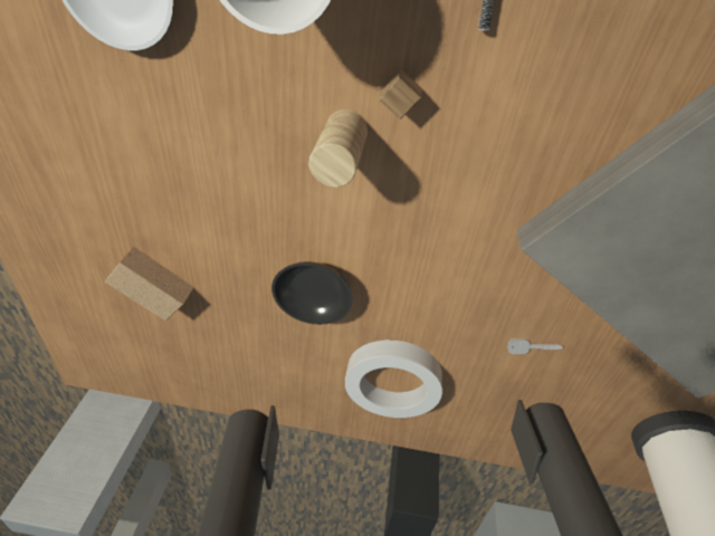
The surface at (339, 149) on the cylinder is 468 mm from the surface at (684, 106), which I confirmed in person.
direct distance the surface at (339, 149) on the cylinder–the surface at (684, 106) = 468 mm.
